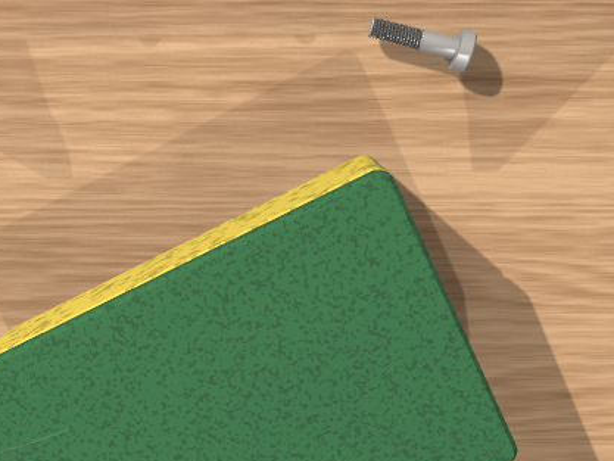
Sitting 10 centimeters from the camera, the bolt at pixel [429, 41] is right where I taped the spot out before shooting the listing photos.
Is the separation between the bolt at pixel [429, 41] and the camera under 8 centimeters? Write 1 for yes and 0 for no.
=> 0
